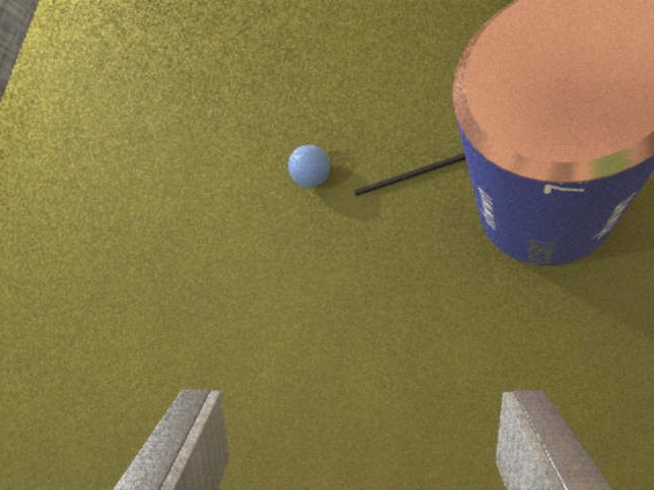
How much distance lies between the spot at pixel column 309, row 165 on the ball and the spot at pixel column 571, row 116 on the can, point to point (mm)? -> That's roughly 167 millimetres.
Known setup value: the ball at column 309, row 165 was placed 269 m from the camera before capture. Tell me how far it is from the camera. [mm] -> That 269 m doesn't fit this picture. I'd estimate 269 millimetres.
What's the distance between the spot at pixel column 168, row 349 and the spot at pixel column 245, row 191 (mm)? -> They're about 117 millimetres apart.
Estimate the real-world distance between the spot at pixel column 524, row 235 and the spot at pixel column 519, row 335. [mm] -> approx 67 millimetres
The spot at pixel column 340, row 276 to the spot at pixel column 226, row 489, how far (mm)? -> Close to 139 millimetres.
